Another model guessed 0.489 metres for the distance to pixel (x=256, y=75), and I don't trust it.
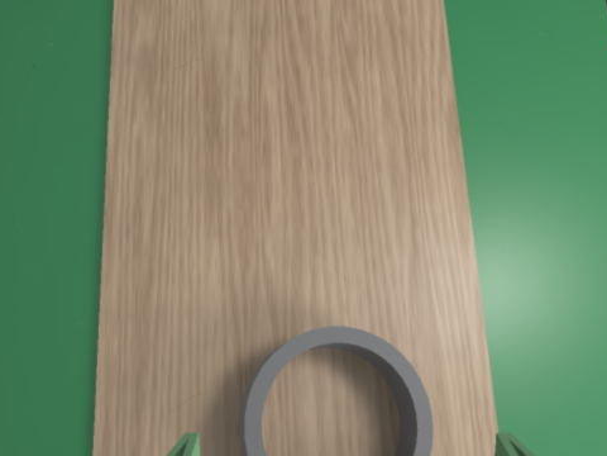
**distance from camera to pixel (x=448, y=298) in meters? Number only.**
0.347

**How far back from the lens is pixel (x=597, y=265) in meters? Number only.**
0.377

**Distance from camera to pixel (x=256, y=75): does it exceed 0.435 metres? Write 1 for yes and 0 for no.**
0

